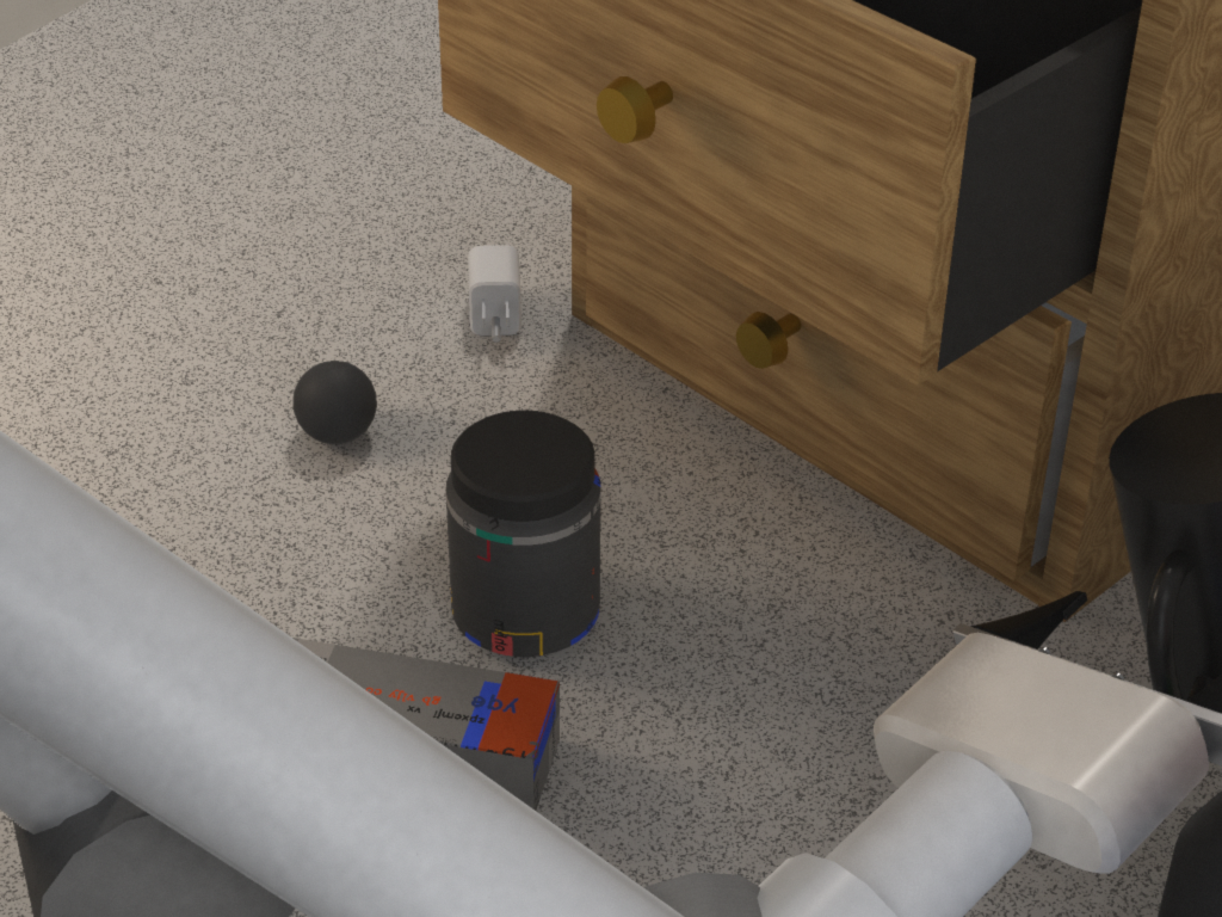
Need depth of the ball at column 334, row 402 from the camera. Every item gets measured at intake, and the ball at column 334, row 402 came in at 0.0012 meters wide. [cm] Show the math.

0.0012 meters can't be right, so I'll go by the picture.
Real size ≈ 4.2 cm
Endpoints: (292, 402), (376, 402)
Size in the image = 376 − 292 = 84 px
Focal length ≈ 2290 px
Distance from the camera = focal length × real size ÷ size in the image = 2290 × 4.2 ÷ 84 = 114.5 cm
